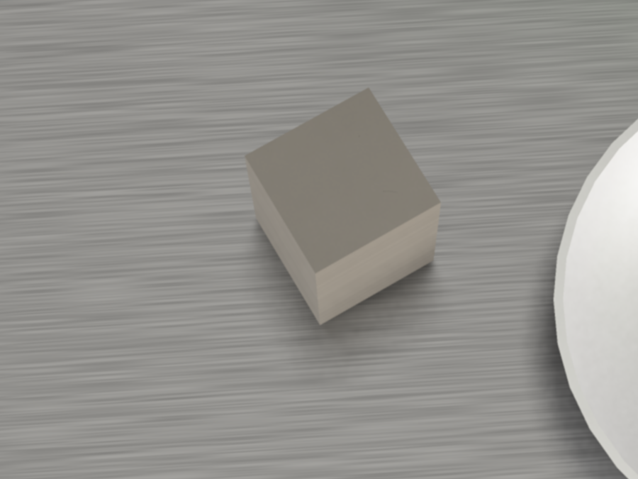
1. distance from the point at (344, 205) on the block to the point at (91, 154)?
11.5 cm
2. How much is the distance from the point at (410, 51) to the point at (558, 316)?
11.7 cm
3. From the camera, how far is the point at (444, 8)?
66.3 cm
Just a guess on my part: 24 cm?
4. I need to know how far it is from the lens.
66.3 cm
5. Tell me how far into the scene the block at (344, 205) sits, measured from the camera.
57.6 cm
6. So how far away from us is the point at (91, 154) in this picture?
65.1 cm
